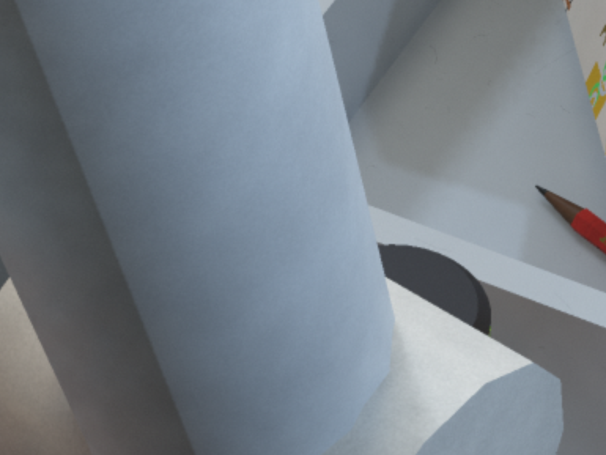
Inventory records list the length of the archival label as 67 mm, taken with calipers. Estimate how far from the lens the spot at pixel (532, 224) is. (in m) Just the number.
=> 0.953
